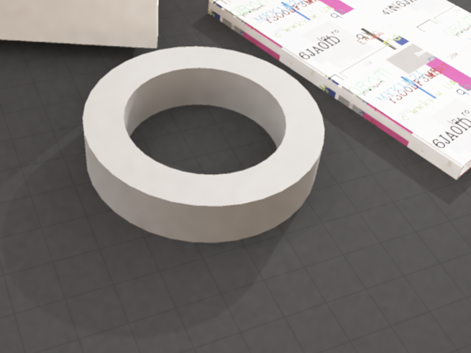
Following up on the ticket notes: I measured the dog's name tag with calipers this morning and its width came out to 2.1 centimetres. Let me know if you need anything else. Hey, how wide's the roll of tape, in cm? around 10.7 centimetres
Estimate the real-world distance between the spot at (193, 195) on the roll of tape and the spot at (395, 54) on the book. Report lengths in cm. around 17.6 centimetres
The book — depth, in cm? around 40.8 centimetres
